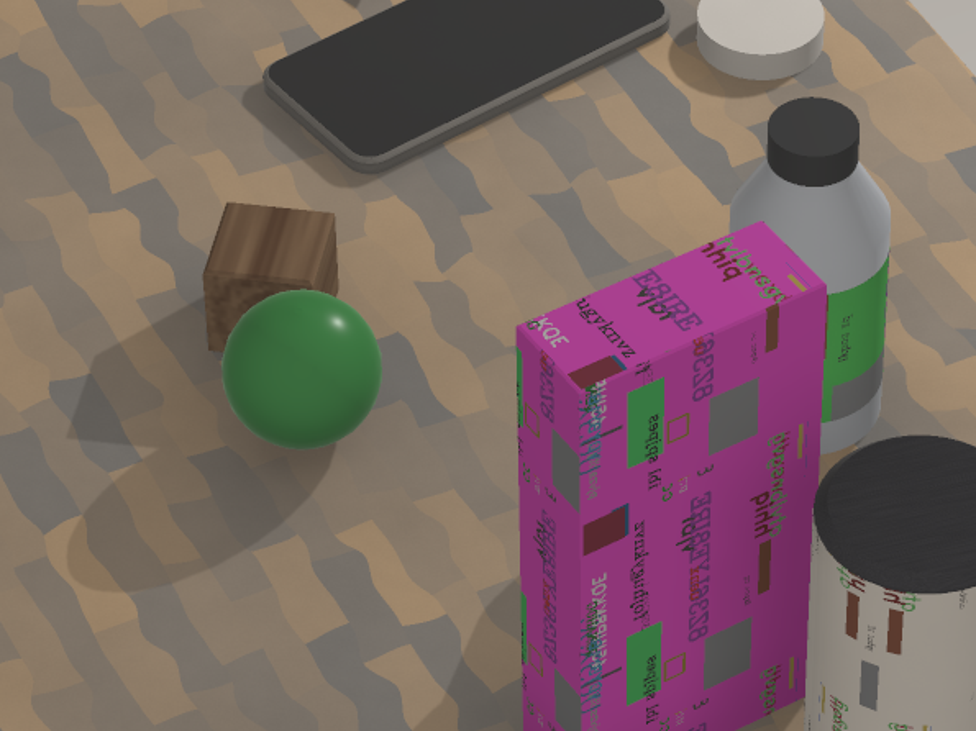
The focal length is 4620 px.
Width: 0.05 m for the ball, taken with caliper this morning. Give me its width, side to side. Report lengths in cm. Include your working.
True span = 5.0 cm (from the question)
No estimate is needed, so the answer is 5.0 cm.
